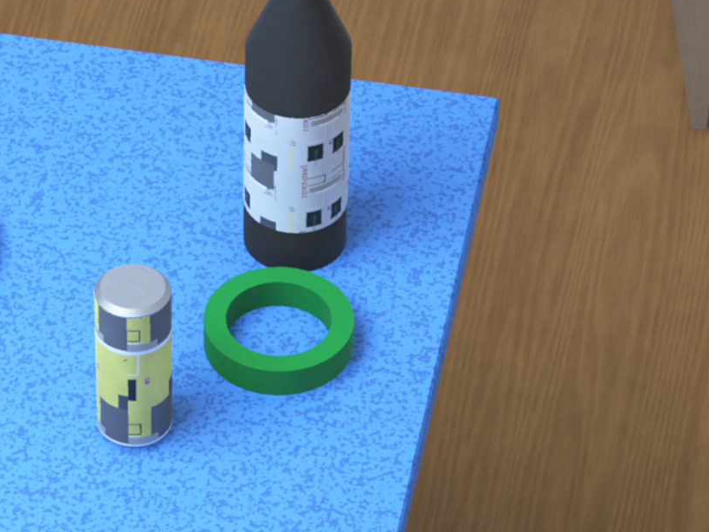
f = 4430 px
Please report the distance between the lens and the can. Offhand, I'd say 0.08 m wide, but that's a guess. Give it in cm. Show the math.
Actual size ≈ 5.3 cm
Edge pixels: (95, 356), (171, 354)
Size in pixels = √((171 − 95)² + (356 − 354)²) = 76 px
Depth = focal length × actual size ÷ size in pixels = 4430 × 5.3 ÷ 76 = 308.9 cm
